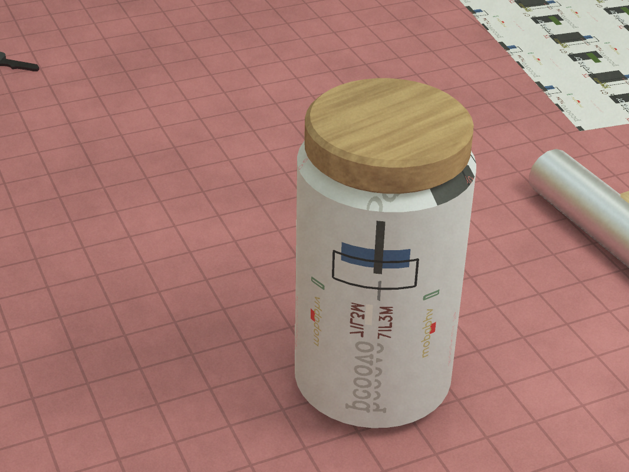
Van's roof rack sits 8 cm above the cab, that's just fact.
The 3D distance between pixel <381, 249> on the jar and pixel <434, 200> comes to 3 cm.
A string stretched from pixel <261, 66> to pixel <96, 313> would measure 26 cm.
